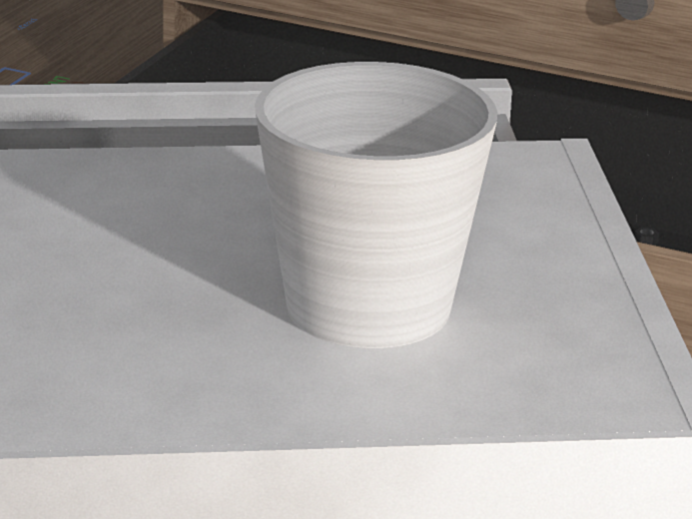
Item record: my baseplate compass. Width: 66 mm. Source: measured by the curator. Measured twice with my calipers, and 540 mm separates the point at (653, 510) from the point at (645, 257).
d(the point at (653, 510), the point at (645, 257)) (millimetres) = 540
